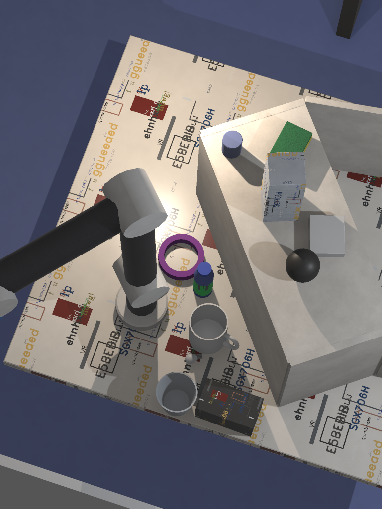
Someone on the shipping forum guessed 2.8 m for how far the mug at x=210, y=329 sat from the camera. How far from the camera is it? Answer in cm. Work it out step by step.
Actual size ≈ 9.0 cm
Edge pixels: (188, 332), (228, 325)
Size in pixels = √((228 - 188)² + (332 - 325)²) = 41 px
Focal length ≈ 1520 px
Depth = focal length × actual size / size in pixels = 1520 × 9.0 / 41 = 333.7 cm
